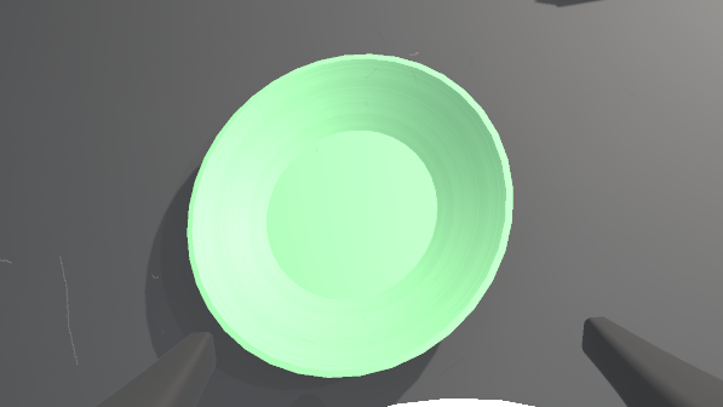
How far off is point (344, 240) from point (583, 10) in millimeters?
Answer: Roughly 182 millimetres
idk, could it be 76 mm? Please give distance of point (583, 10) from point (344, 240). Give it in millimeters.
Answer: Roughly 182 millimetres
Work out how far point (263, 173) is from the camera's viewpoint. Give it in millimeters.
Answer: Roughly 278 millimetres
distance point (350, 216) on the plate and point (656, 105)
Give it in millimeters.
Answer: Roughly 163 millimetres
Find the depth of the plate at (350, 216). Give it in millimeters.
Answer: Roughly 261 millimetres
